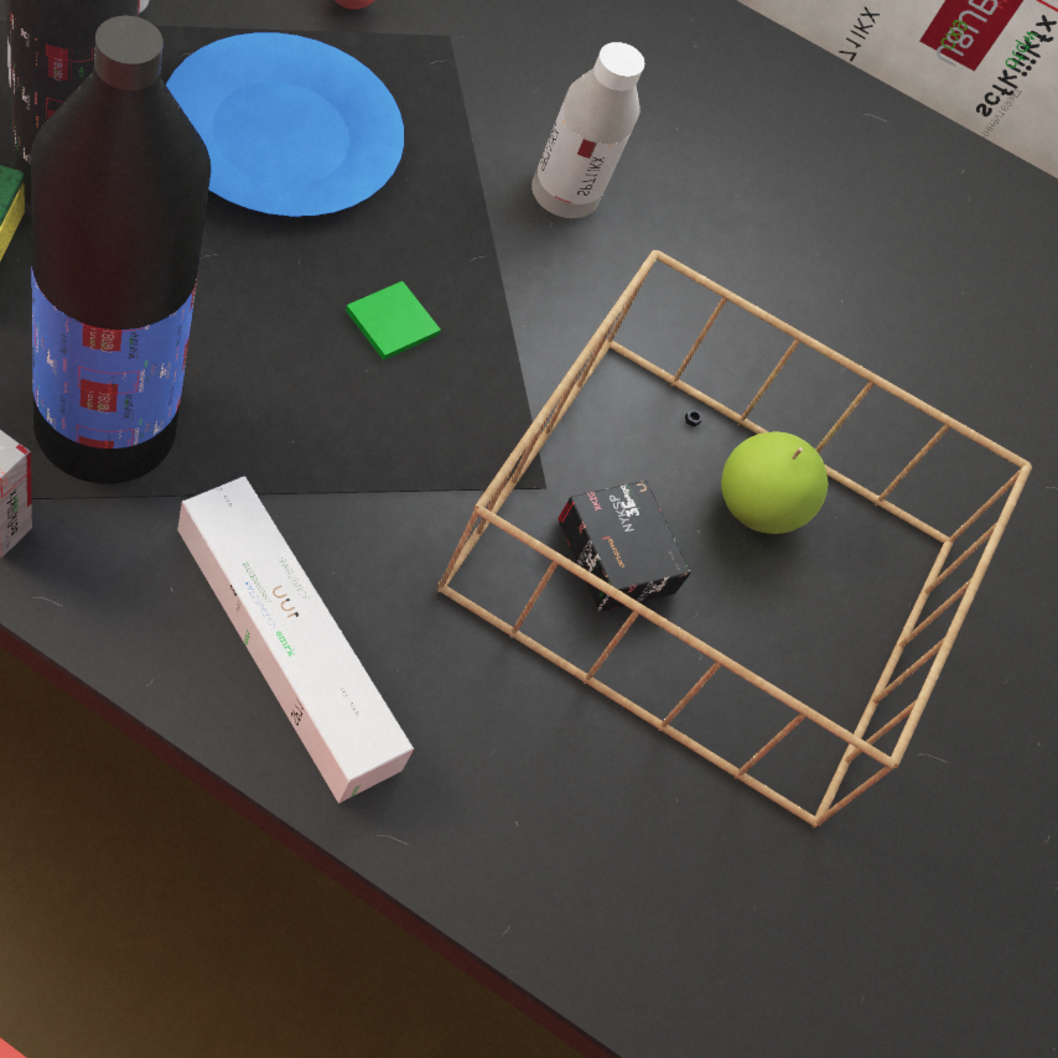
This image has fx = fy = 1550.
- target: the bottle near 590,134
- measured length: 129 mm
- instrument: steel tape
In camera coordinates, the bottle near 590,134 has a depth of 1029 mm.
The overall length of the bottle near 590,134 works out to 129 mm.
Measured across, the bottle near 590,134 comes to 48 mm.
